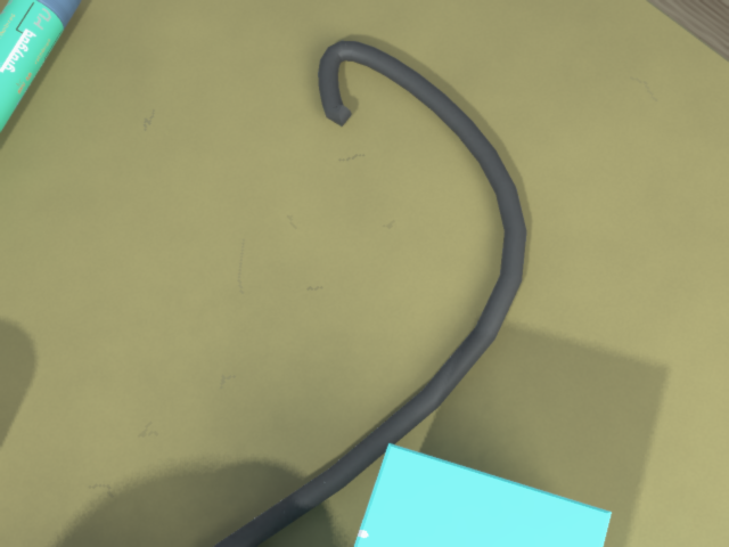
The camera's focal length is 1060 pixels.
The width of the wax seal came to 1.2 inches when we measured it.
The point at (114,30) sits 13.3 inches from the camera.
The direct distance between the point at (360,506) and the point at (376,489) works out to 1.8 inches.
